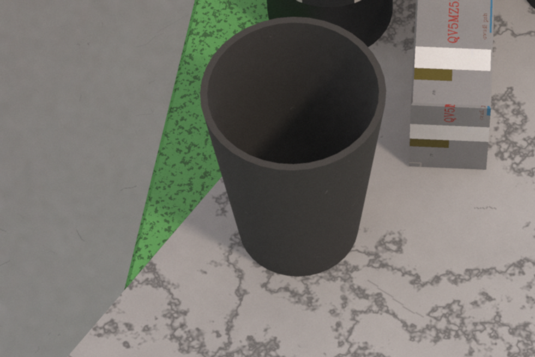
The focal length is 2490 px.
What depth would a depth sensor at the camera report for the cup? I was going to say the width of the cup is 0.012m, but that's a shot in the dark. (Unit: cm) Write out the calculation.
Real span ≈ 7.2 cm
Edges: (220, 168), (381, 120)
Span in the image = sqrt((381 - 220)^2 + (168 - 120)^2) = 168 px
Depth = focal length * real span / span in the image = 2490 * 7.2 / 168 = 106.7 cm
